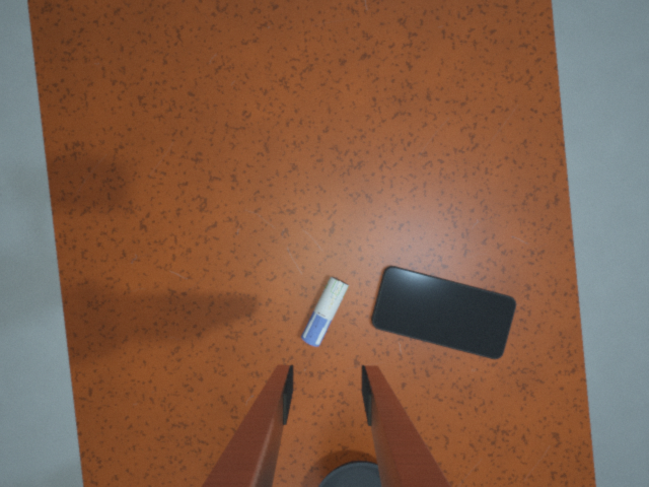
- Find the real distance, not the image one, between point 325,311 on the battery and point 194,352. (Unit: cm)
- Approx. 14.9 cm.
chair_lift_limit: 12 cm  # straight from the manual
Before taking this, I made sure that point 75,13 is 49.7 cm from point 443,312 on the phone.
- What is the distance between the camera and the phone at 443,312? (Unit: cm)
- Approx. 35 cm.
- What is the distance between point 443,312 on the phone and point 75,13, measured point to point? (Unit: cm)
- 49.7 cm.
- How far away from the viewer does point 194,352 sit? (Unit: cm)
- Approx. 36 cm.
